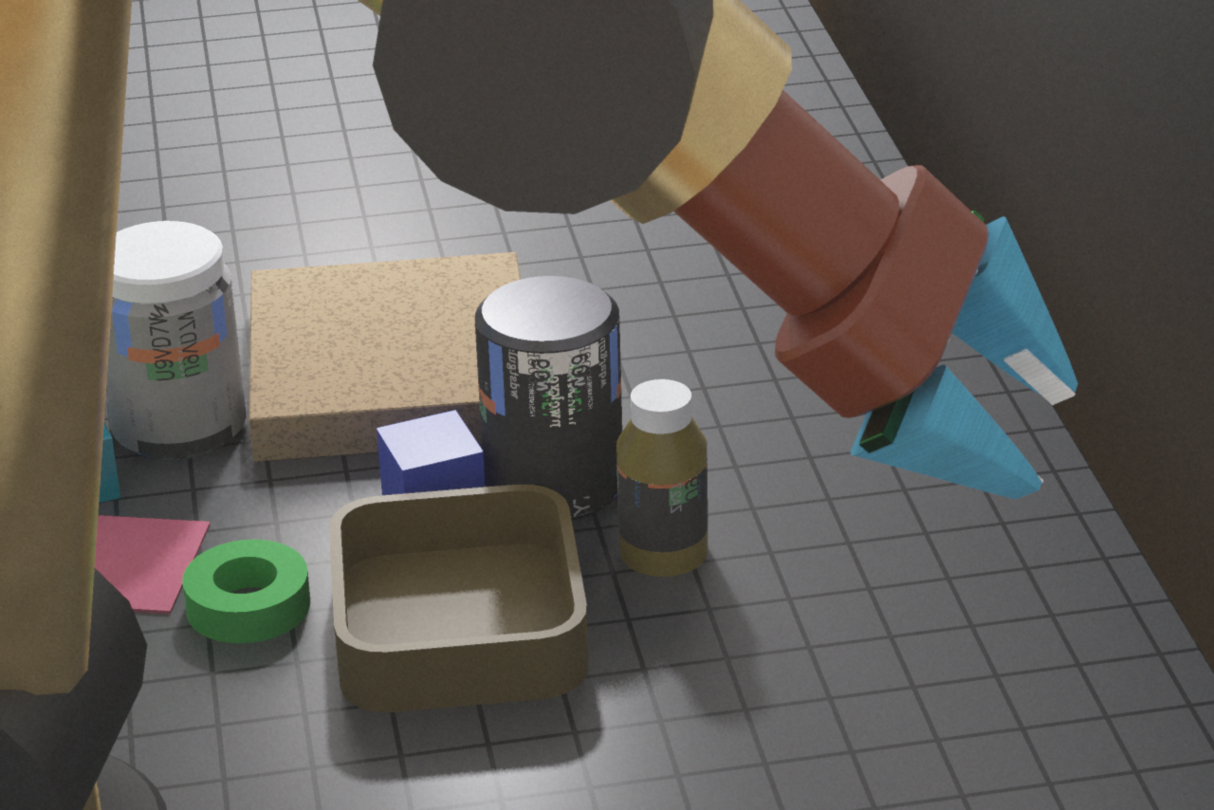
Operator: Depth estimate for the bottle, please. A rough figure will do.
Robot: 140 centimeters
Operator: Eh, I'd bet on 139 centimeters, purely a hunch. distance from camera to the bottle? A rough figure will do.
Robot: 140 centimeters
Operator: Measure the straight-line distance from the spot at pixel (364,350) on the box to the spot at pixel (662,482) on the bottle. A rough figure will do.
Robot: 25 centimeters
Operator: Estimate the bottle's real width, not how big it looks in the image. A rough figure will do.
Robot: 4 centimeters
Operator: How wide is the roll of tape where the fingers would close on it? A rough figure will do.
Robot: 6 centimeters
